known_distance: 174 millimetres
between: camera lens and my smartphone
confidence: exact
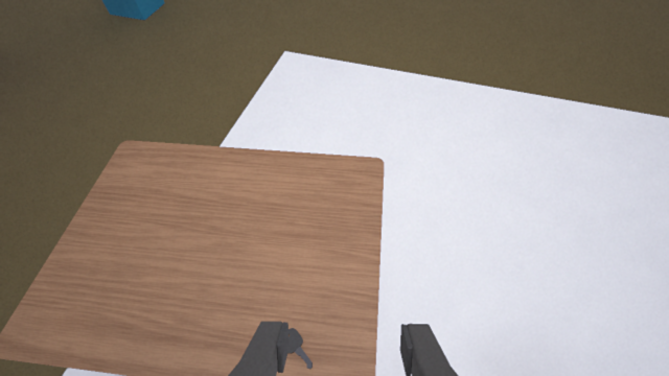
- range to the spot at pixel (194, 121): 1392 millimetres
